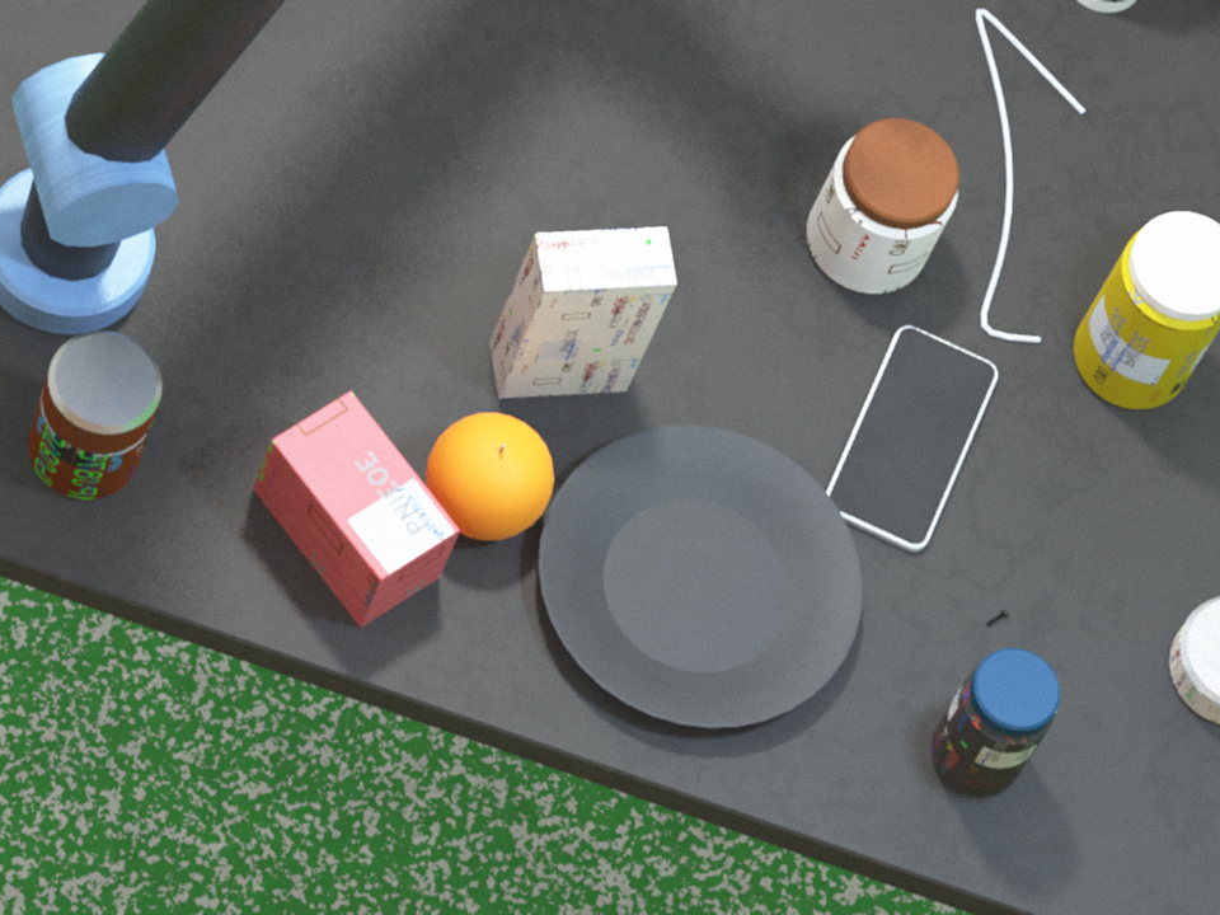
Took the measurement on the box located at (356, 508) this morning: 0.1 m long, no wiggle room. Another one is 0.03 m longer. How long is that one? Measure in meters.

0.13 m

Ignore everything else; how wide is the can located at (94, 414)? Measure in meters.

0.05 m

